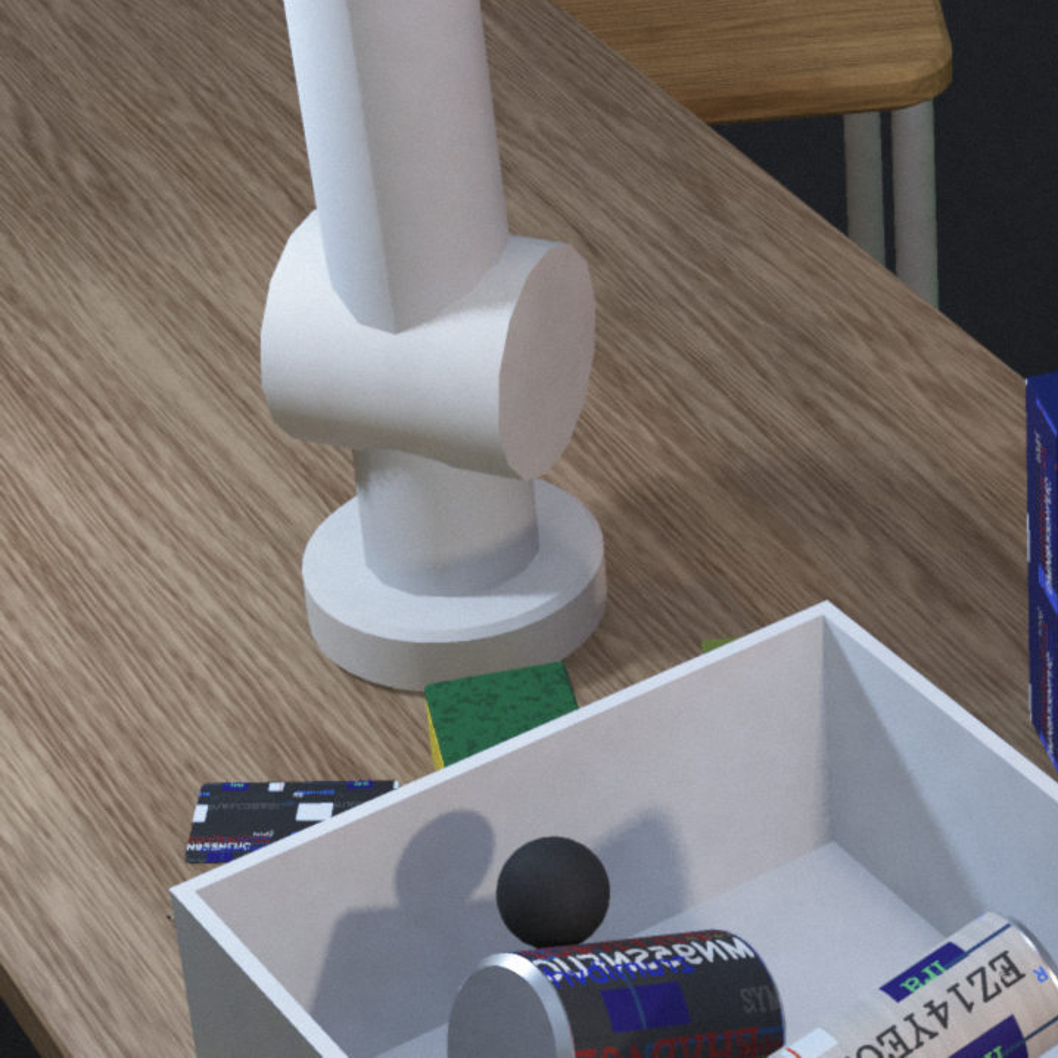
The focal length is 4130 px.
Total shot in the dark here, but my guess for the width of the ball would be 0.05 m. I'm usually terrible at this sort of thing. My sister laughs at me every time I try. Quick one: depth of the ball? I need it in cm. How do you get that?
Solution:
Actual size: about 4.2 cm
Opposite edges: (497, 892), (609, 892)
Size in the image = 609 - 497 = 112 px
Distance = focal length * actual size / size in the image = 4130 * 4.2 / 112 = 154.9 cm
